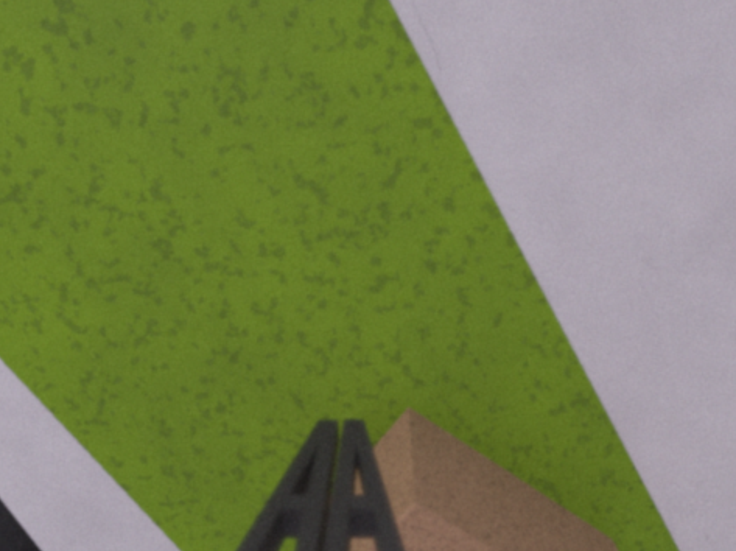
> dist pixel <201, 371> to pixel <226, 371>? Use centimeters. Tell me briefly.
Approximately 1.2 cm.
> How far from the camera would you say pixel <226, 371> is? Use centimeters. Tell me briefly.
About 21.2 cm from the camera.
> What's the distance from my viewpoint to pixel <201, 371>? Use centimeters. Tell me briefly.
About 21.3 cm from the camera.
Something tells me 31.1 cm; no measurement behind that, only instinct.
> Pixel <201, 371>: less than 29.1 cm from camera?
yes
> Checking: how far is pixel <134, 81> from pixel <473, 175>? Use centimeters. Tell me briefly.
Roughly 13.4 cm in a straight line.
